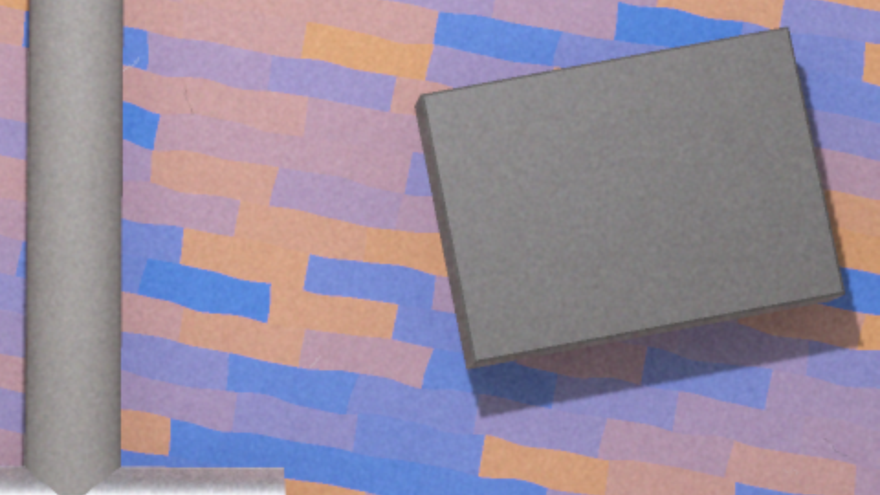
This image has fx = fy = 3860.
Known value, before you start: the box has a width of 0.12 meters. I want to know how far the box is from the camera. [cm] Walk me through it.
Actual size ~ 12.0 cm, as given
Endpoints: (440, 232), (816, 162)
Size in the image = sqrt((816 - 440)**2 + (232 - 162)**2) = 382 px
Depth = focal length * actual size / size in the image = 3860 * 12.0 / 382 = 121.3 cm
